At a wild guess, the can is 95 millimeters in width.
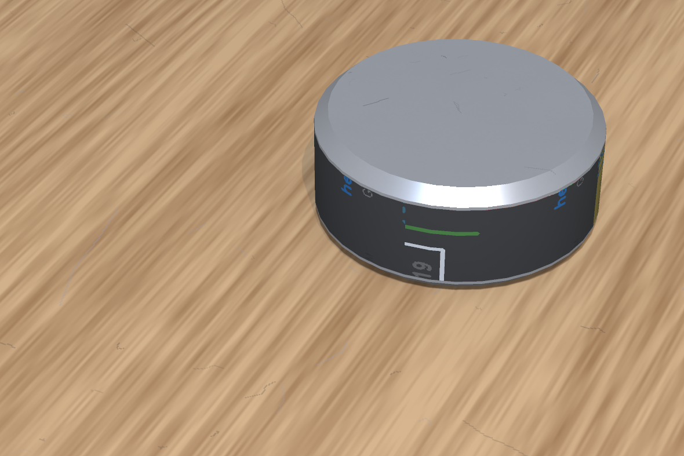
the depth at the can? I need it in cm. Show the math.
Actual span ≈ 8.2 cm
Endpoints: (315, 162), (603, 162)
Apparent span = 603 − 315 = 288 px
Focal length ≈ 1900 px
Distance from the camera = focal length × actual span / apparent span = 1900 × 8.2 / 288 = 54.1 cm
